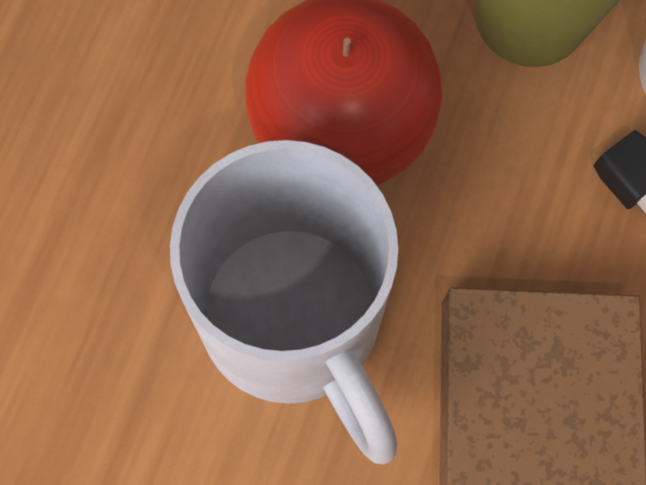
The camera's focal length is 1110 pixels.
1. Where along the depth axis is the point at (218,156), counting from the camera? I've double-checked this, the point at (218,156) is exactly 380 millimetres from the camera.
Depth: 380 millimetres.
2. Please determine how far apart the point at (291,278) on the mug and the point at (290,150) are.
78 millimetres
